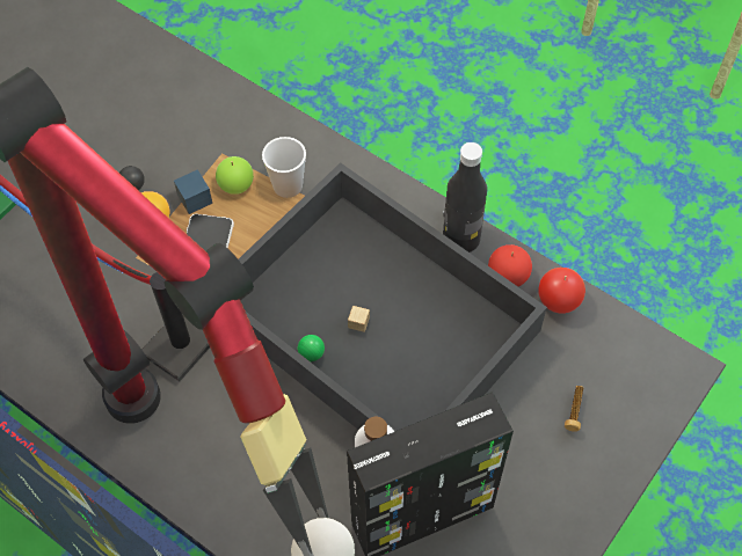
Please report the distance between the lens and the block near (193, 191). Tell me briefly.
Depth: 181 centimeters.
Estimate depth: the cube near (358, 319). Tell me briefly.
Maybe 171 centimeters.
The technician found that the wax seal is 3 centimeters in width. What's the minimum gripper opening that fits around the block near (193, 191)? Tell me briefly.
About 5 centimeters.
